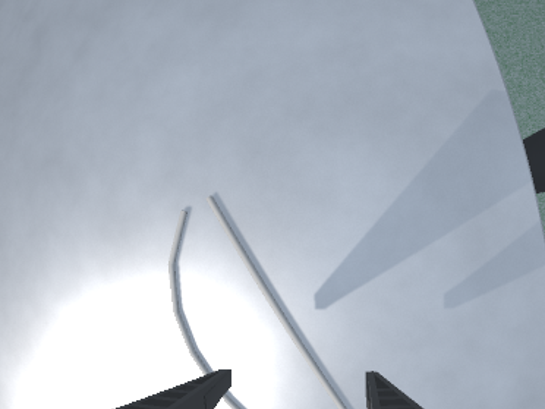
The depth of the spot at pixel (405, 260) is 193 millimetres.
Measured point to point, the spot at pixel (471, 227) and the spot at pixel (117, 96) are 230 millimetres apart.
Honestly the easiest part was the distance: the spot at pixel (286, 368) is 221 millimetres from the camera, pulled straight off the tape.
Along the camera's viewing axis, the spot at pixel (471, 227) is 203 millimetres out.
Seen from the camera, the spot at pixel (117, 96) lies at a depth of 261 millimetres.
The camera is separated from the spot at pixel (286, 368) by 221 millimetres.
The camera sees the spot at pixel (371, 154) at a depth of 219 millimetres.
